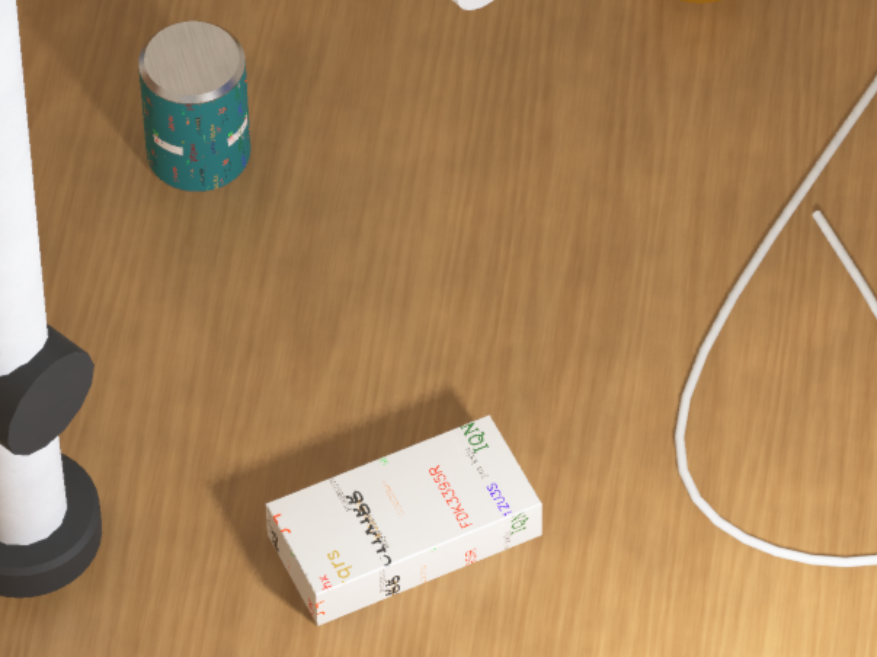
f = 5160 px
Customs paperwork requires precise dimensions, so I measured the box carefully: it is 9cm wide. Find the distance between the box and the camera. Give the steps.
Actual size: about 9.0 cm (as stated)
Edges: (380, 459), (428, 578)
Size in the image = sqrt((428 - 380)^2 + (578 - 459)^2) = 128 px
Distance from the camera = focal length * actual size / size in the image = 5160 * 9.0 / 128 = 362.8 cm
